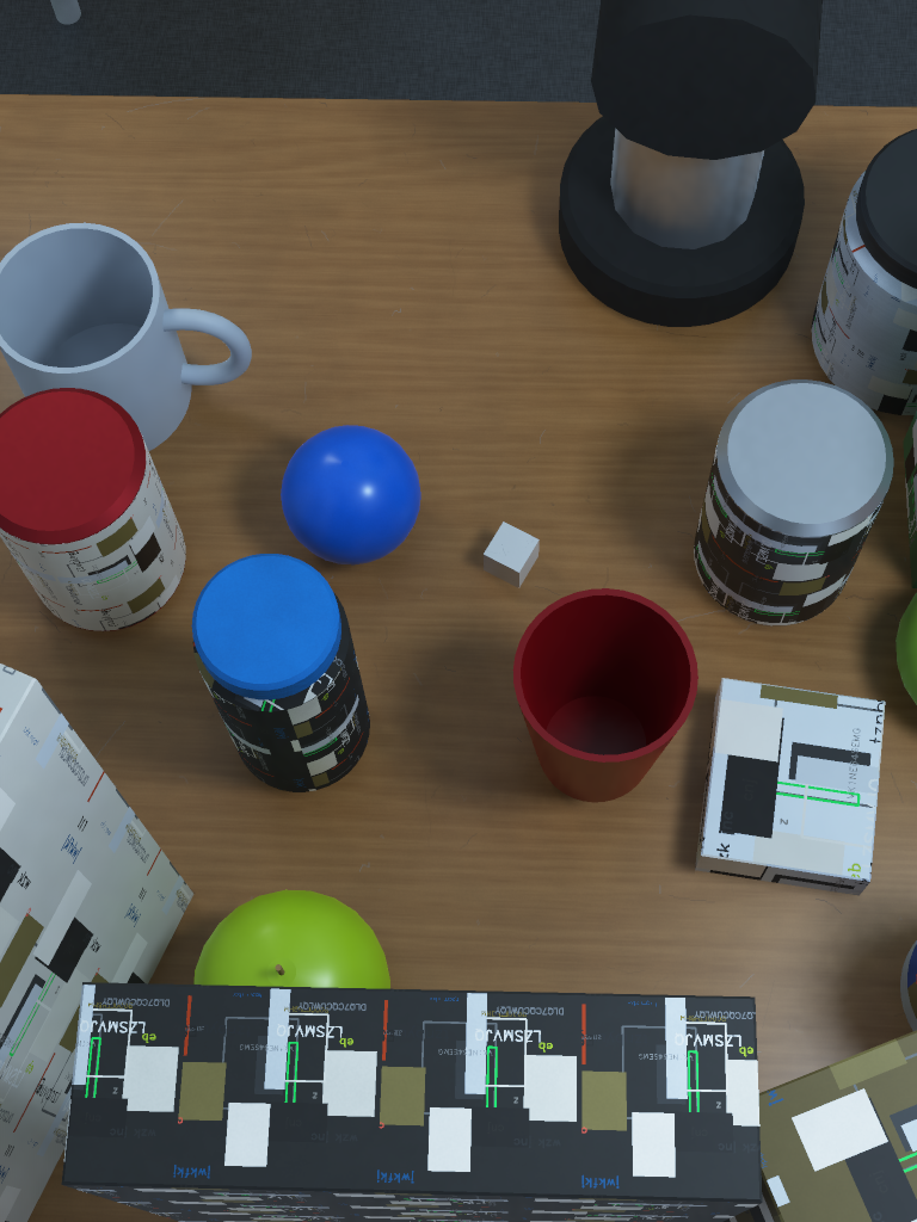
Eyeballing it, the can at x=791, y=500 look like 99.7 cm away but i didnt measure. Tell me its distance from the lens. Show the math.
Actual size ~ 7.1 cm
Edge pixels: (709, 476), (869, 529)
Size in pixels = sqrt((869 - 709)**2 + (529 - 476)**2) = 169 px
Focal length ~ 1790 px
Depth = focal length * actual size / size in pixels = 1790 * 7.1 / 169 = 75.2 cm
